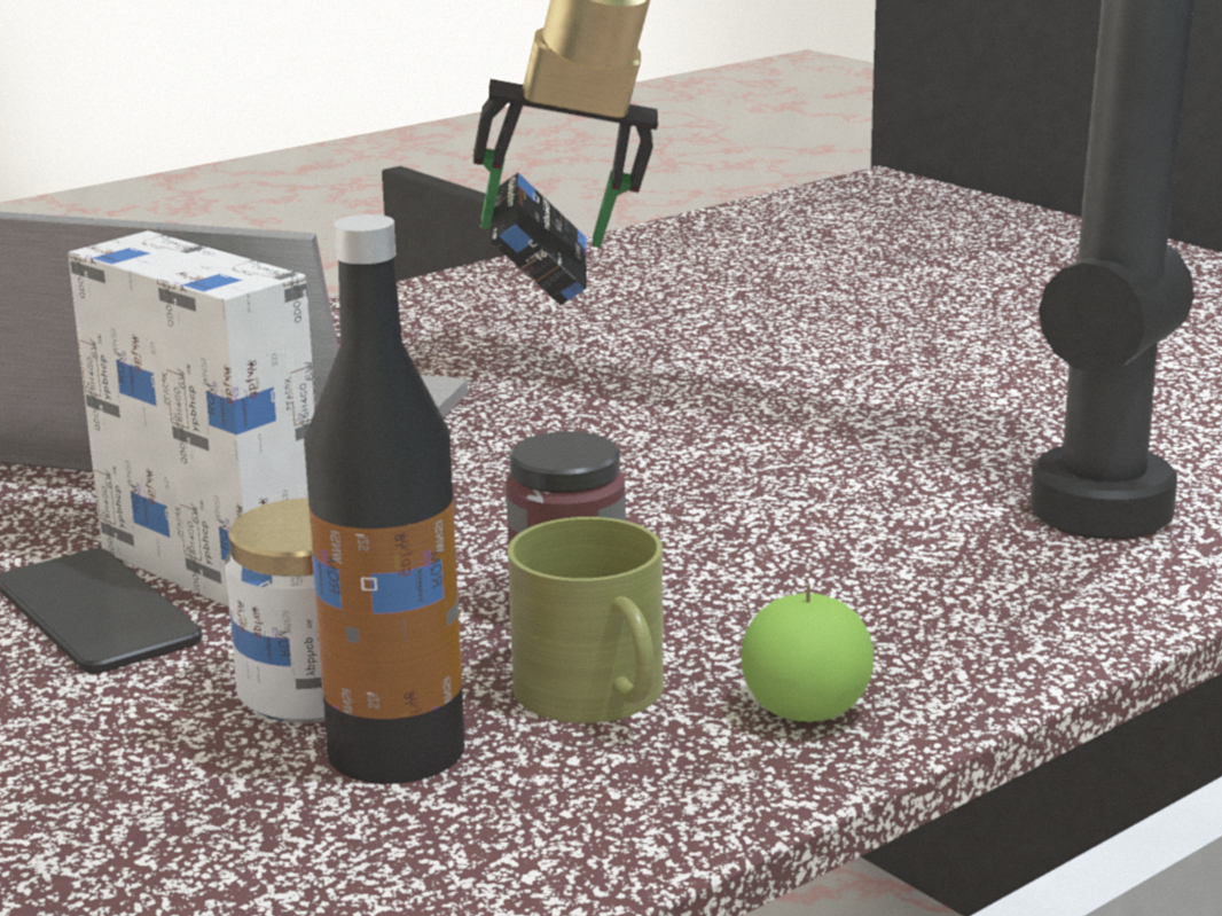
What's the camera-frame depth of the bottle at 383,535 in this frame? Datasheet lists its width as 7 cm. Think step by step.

Real span: about 7.0 cm (as stated)
Edge pixels: (308, 503), (451, 495)
Span in pixels = sqrt((451 - 308)^2 + (503 - 495)^2) = 143 px
Focal length: about 2150 px
Distance = focal length * real span / span in pixels = 2150 * 7.0 / 143 = 105.2 cm
